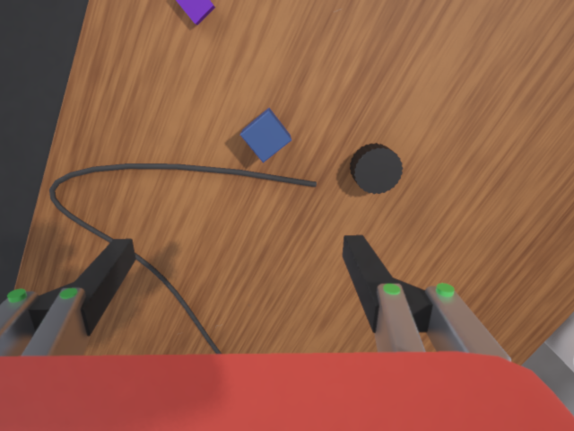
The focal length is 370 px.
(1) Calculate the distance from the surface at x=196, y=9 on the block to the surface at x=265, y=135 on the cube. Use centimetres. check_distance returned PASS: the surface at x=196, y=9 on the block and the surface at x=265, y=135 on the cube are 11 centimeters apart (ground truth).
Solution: It comes to 11 centimeters.
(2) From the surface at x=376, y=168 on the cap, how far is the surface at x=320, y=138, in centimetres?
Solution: I get 6 centimeters.
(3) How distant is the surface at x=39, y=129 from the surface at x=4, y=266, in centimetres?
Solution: 60 centimeters
